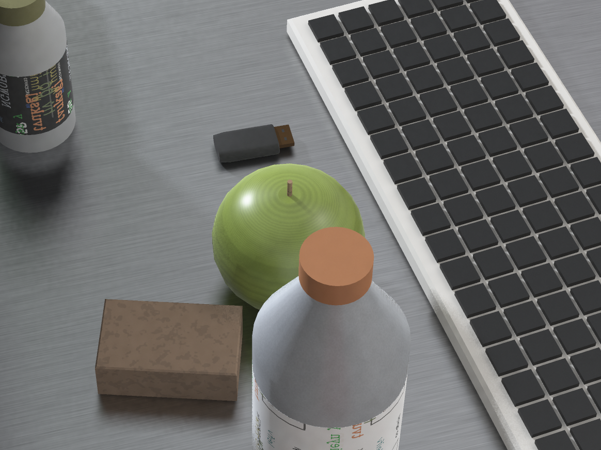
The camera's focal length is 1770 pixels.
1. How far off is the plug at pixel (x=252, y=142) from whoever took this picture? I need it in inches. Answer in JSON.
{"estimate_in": 39}
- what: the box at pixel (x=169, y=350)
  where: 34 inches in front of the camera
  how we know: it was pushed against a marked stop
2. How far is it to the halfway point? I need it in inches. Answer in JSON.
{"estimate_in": 17}
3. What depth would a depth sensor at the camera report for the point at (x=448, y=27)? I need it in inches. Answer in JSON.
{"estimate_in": 40}
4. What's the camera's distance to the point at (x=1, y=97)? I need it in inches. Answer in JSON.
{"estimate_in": 37}
